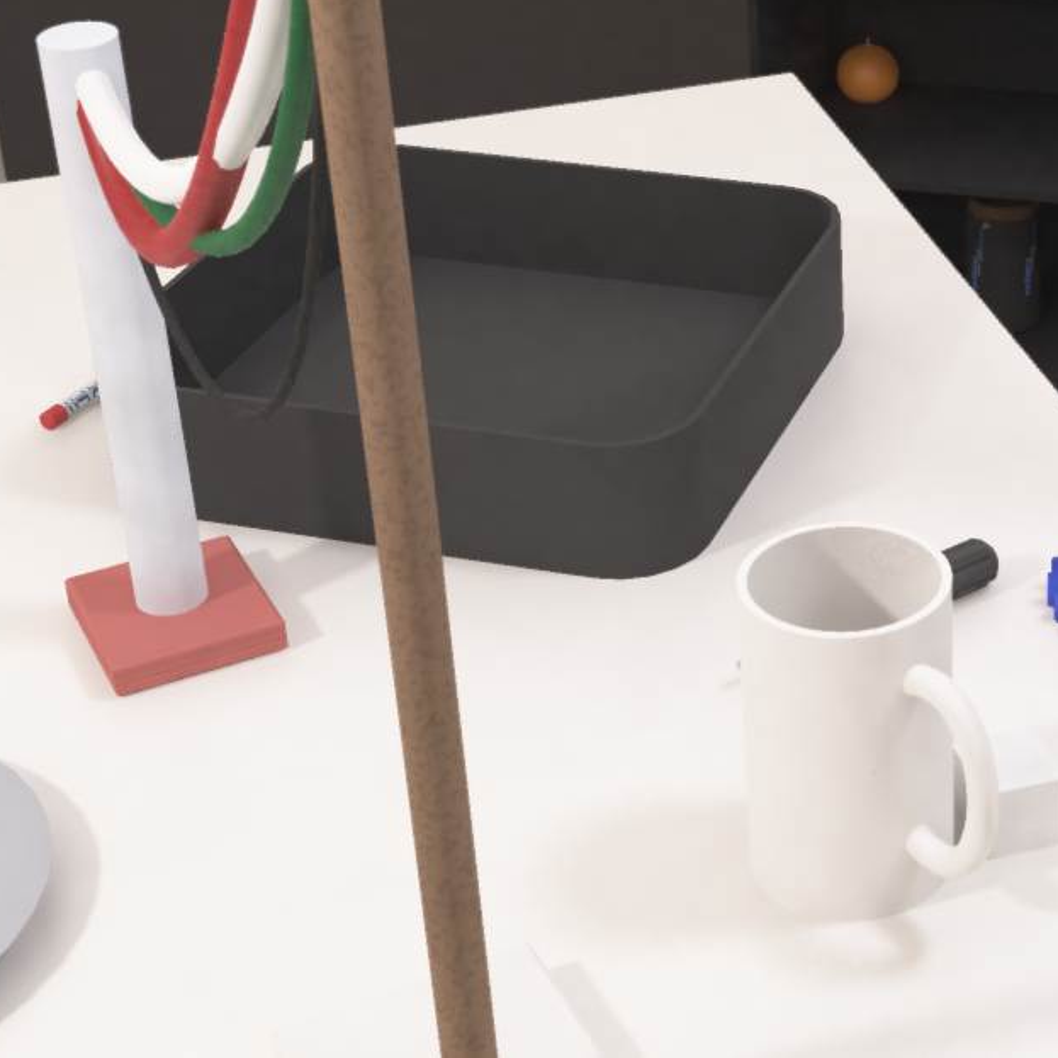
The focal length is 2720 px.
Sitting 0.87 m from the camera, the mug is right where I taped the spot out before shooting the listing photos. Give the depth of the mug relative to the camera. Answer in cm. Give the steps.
Distance from the camera = 87.0 cm (as stated)
So the depth is 87.0 cm.
